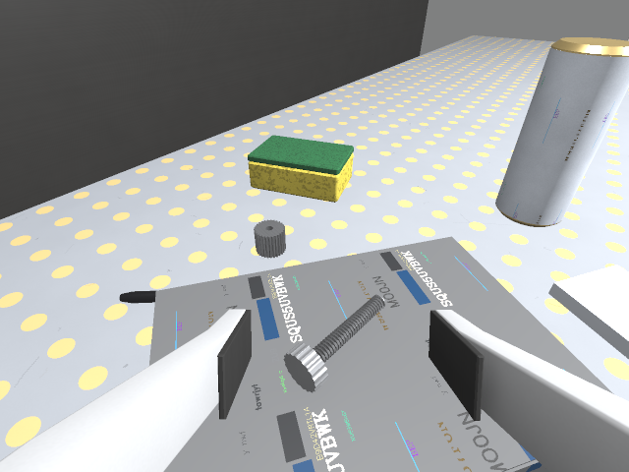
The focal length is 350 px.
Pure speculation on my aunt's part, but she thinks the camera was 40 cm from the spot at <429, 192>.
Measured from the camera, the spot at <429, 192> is 34.3 cm away.
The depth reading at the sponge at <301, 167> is 31.4 cm.
